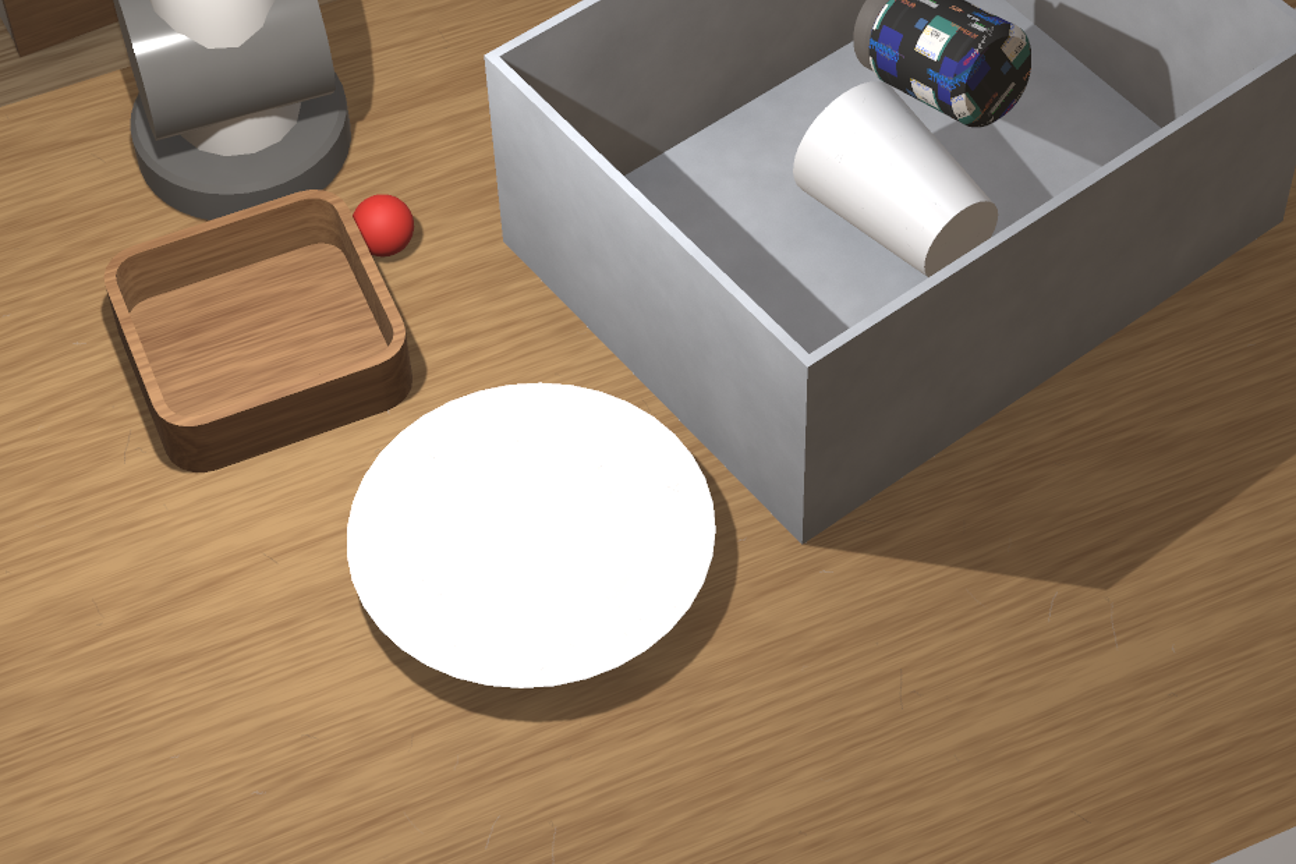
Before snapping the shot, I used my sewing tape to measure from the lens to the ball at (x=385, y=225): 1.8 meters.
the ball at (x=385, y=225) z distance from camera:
1.8 meters
